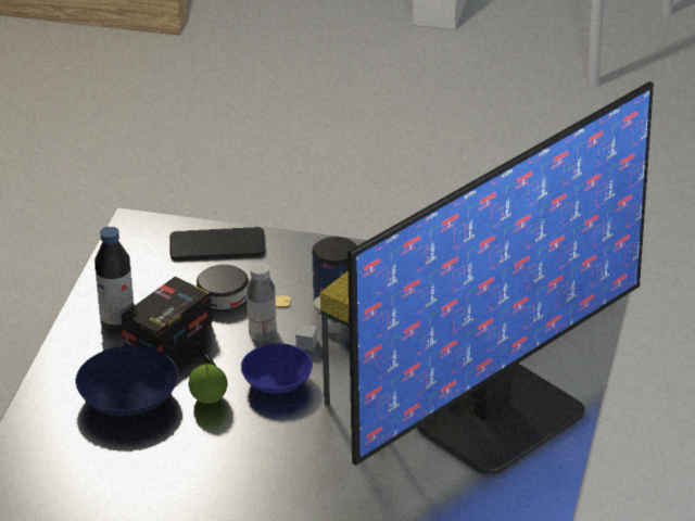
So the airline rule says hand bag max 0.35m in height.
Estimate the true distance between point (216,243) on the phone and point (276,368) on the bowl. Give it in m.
0.34
